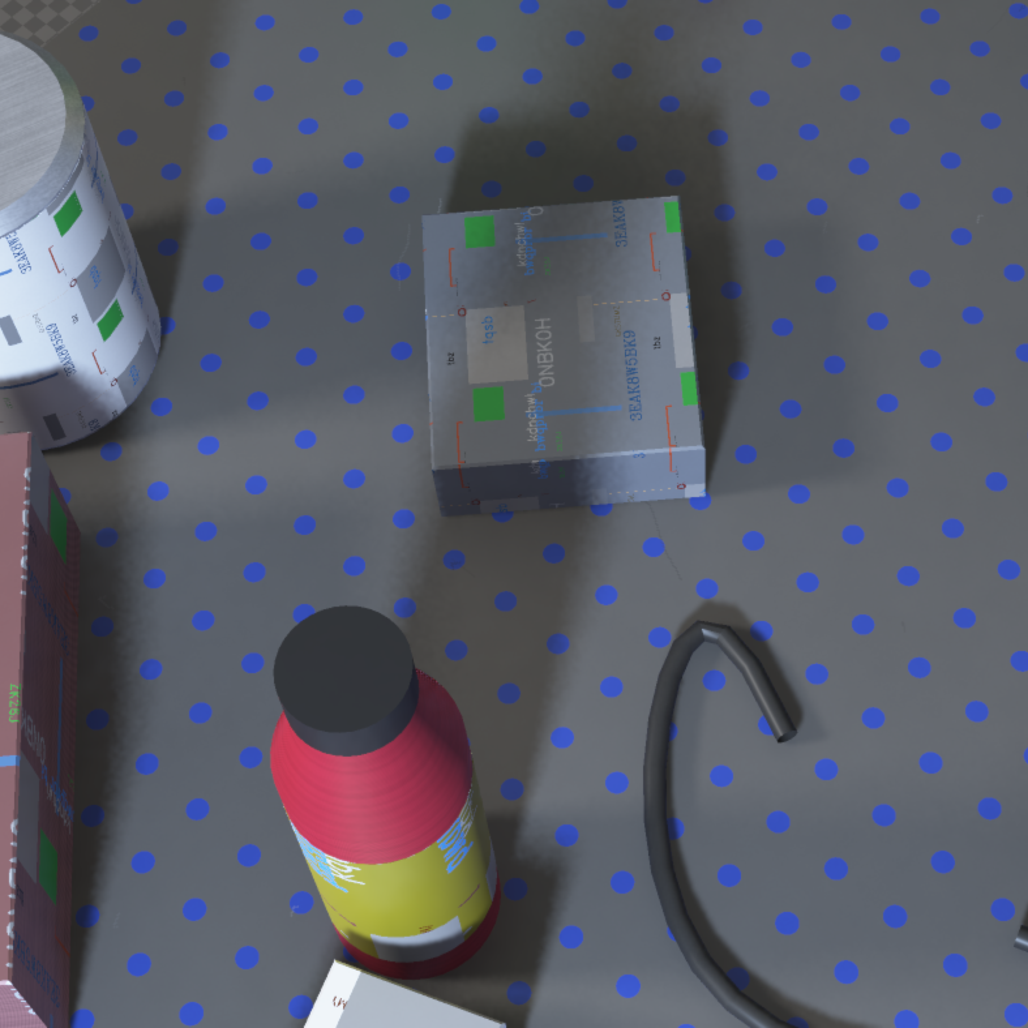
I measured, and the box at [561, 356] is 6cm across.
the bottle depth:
44cm.
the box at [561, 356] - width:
6cm.
